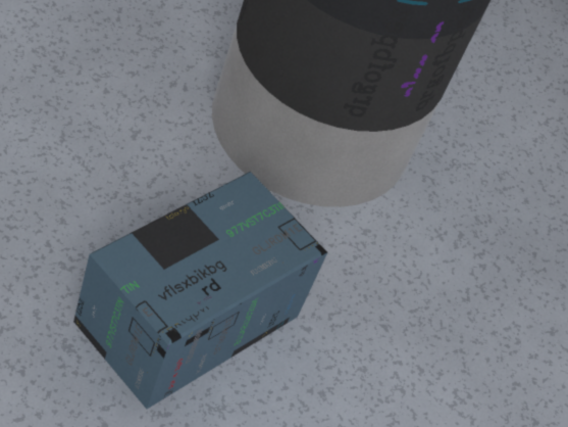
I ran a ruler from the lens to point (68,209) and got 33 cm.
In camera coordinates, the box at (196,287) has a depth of 28.9 cm.
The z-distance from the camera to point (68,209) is 33 cm.
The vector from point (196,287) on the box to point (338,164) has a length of 6.7 cm.
